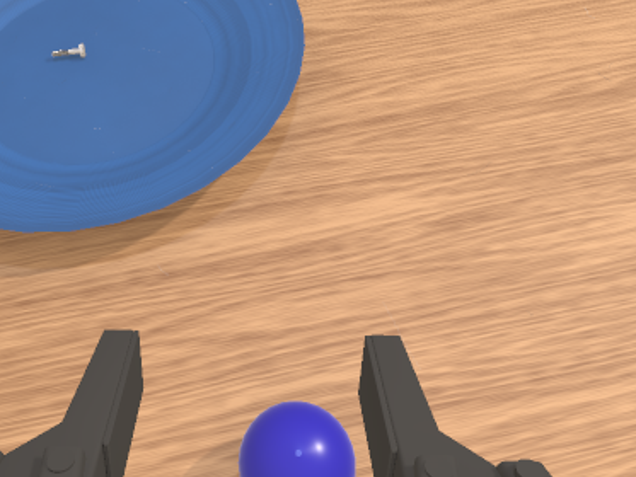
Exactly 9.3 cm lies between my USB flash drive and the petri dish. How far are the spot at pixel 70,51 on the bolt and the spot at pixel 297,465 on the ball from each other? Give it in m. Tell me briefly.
Looks like 0.242 meters.
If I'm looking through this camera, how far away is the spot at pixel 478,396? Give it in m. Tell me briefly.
0.255 meters from the camera.
